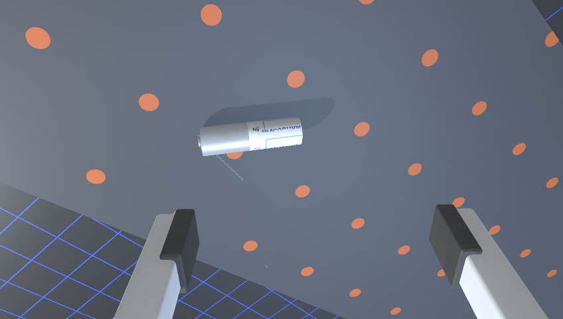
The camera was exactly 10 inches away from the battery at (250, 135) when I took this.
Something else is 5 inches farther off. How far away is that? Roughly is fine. 15 inches
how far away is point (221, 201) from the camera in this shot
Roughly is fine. 12 inches
